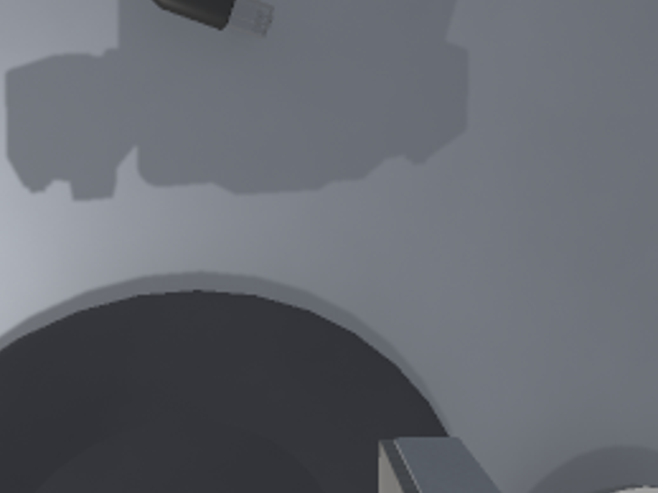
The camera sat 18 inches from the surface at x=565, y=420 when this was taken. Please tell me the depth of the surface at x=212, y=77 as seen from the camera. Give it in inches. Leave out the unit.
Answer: 14.2
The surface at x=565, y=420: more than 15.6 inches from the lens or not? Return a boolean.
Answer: True
